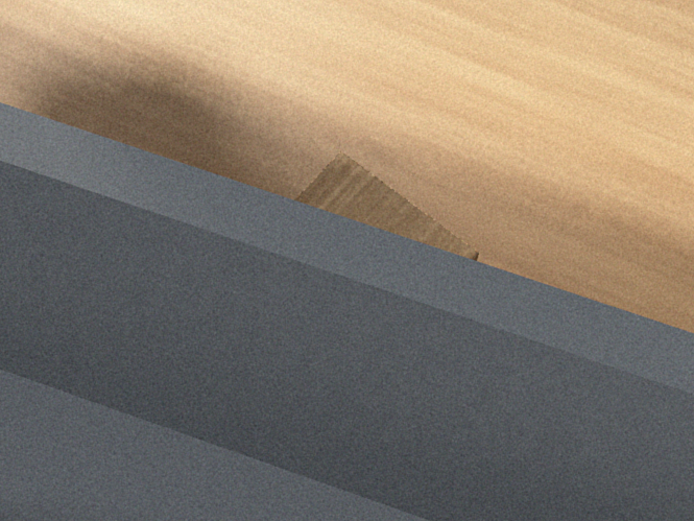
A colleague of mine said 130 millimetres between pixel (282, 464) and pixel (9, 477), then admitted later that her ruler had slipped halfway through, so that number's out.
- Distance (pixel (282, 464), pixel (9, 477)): 65 millimetres
